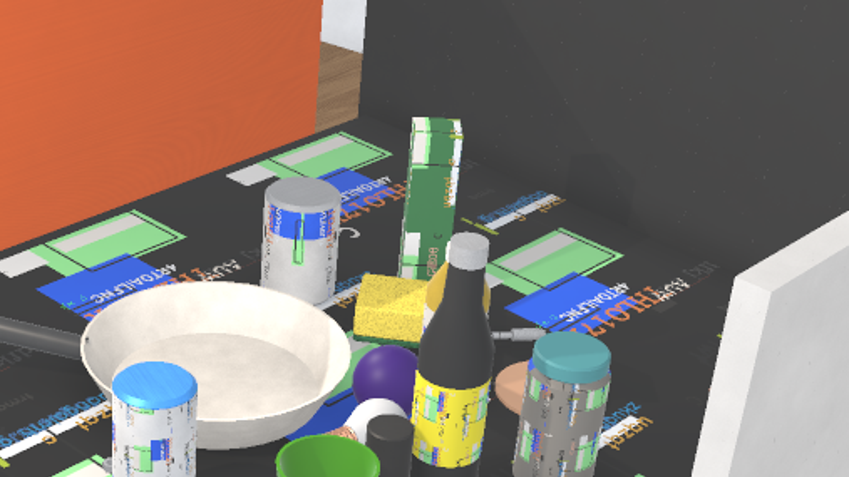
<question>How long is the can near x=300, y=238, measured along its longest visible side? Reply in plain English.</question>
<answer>The true length of the can near x=300, y=238, not its pixel size, is 0.12 meters.</answer>
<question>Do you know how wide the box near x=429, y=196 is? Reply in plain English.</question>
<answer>In reality, the box near x=429, y=196 is 0.05 meters wide.</answer>
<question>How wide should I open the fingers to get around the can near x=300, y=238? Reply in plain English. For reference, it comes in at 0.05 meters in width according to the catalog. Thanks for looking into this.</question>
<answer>The true width of the can near x=300, y=238 is 0.05 meters.</answer>
